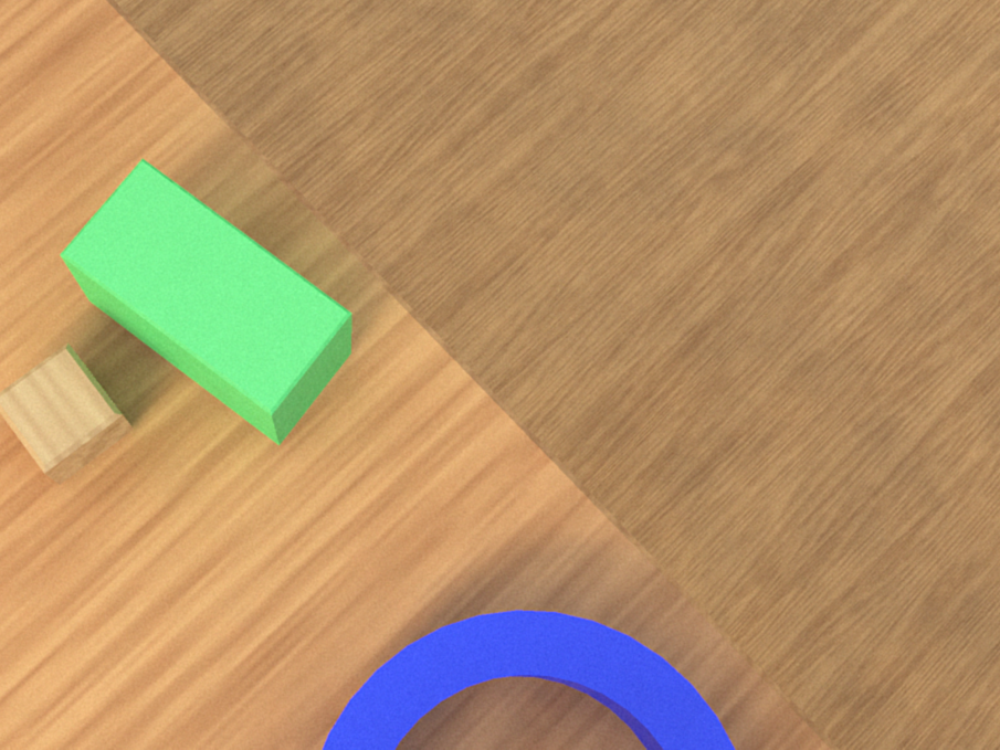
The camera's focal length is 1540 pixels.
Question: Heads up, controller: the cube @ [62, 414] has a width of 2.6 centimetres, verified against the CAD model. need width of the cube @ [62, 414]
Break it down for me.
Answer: Physical span = 2.6 cm (your figure)
There's nothing to calculate: the width is 2.6 cm.
